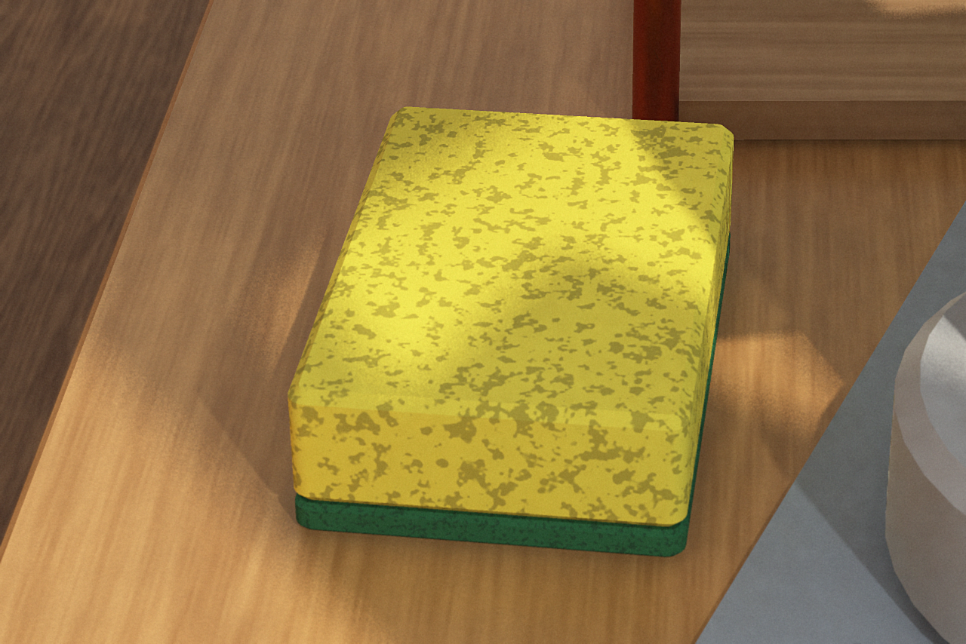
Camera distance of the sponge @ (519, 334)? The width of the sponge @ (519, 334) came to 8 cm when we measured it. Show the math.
Physical span ≈ 8.0 cm (your figure)
Edges: (318, 311), (715, 342)
Span in the image = √((715 - 318)² + (342 - 311)²) = 398 px
Focal length ≈ 2790 px
Distance = focal length × physical span / span in the image = 2790 × 8.0 / 398 = 56.1 cm
